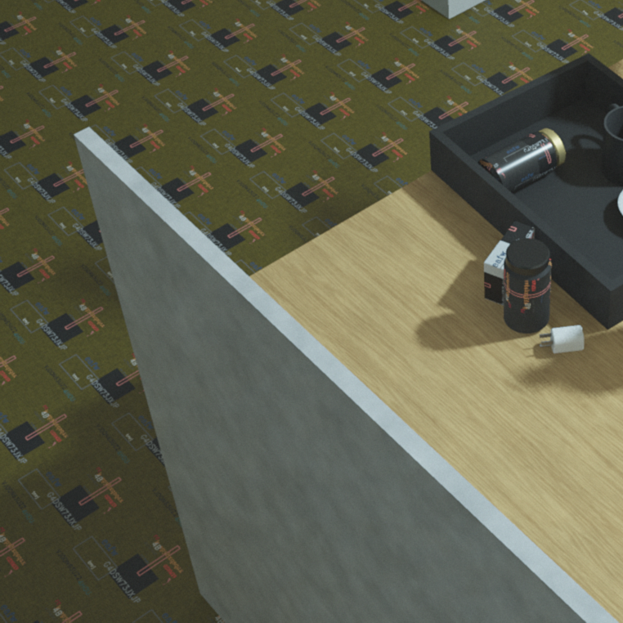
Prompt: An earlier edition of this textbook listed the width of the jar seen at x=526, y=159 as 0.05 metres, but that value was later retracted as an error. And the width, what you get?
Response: approx. 0.06 metres

